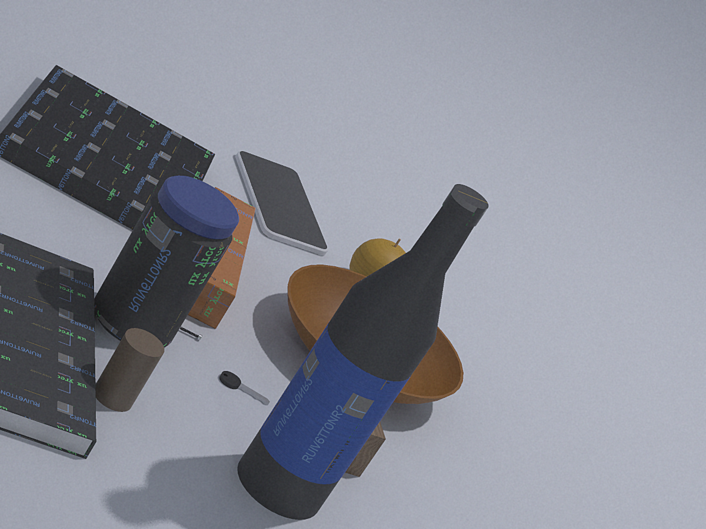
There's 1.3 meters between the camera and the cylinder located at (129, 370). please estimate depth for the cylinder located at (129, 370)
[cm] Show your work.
Depth ≈ 130.0 cm, as given
No estimate is needed, so the answer is 130.0 cm.
